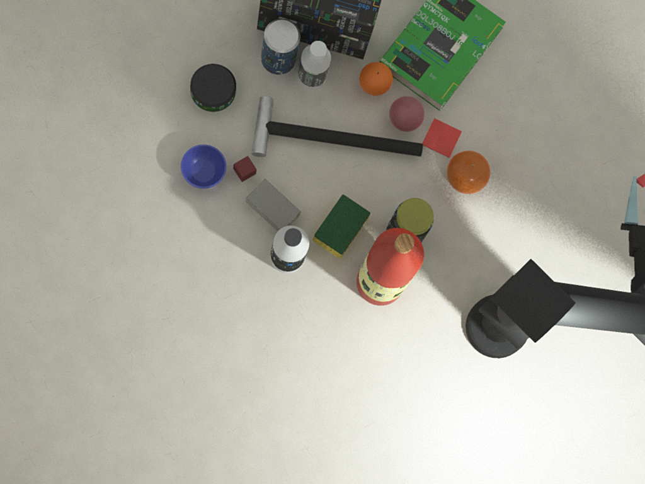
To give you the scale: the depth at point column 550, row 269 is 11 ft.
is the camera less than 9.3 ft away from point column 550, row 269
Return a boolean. False
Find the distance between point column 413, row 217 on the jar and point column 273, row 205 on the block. I get 1.1 ft.
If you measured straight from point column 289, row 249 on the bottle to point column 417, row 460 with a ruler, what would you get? Straight line: 1.8 ft.
